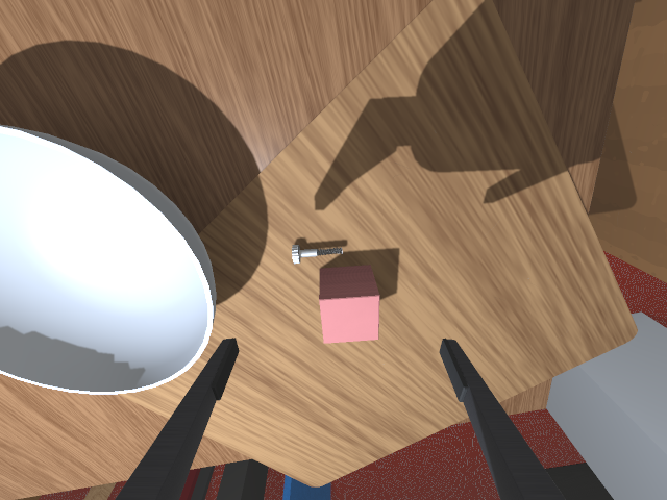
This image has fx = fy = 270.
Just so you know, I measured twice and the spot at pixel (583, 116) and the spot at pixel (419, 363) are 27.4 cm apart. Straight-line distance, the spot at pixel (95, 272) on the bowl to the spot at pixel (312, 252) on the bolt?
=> 19.4 cm
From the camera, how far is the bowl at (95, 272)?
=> Depth: 24.2 cm.
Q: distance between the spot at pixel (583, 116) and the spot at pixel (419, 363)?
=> 27.4 cm
